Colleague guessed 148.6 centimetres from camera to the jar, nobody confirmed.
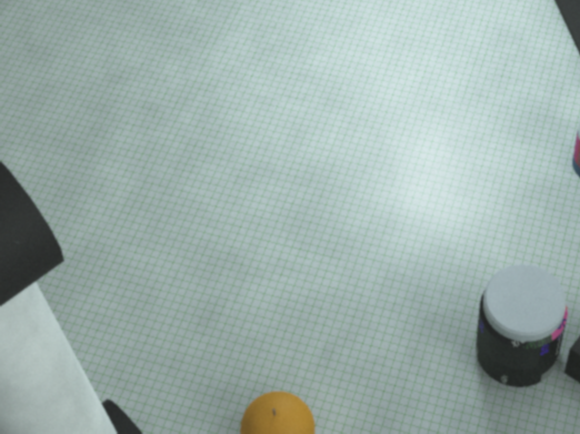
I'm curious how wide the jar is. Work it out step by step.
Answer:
Distance from the camera ≈ 106.9 cm
Opposite edges: (478, 317), (563, 334)
Span in pixels = √((563 - 478)² + (334 - 317)²) = 87 px
Focal length ≈ 1220 px
Physical span = distance from the camera · span in pixels / focal length = 106.9 · 87 / 1220 = 7.6 cm
